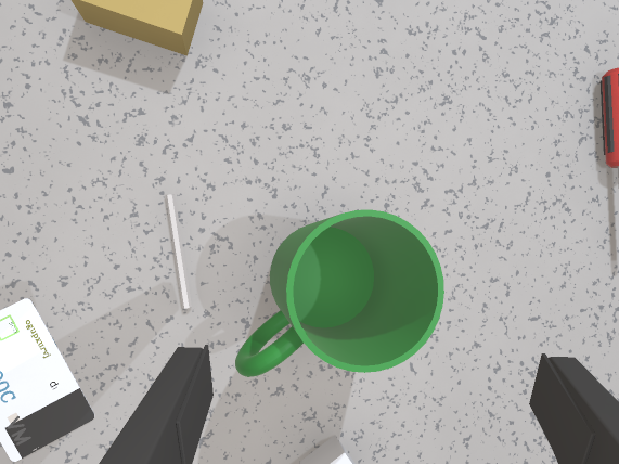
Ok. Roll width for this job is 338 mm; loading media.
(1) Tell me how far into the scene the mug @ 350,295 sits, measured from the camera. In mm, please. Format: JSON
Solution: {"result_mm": 328}
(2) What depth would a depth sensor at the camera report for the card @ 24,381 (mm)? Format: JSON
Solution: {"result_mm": 300}
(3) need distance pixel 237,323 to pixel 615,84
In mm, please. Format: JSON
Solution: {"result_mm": 314}
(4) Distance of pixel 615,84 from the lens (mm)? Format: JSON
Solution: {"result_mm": 348}
